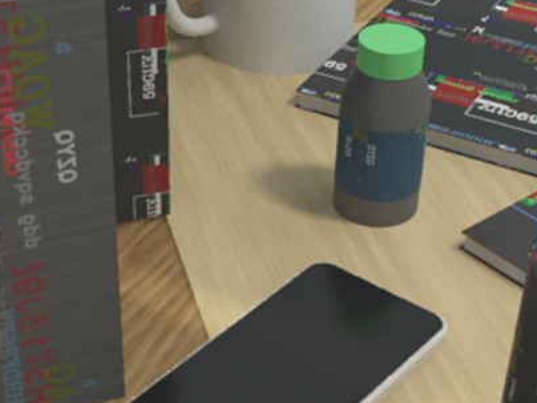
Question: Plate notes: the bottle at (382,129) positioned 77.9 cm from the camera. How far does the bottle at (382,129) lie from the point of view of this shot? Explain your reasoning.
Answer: Depth ≈ 77.9 cm (as stated)
No estimate is needed, so the answer is 77.9 cm.
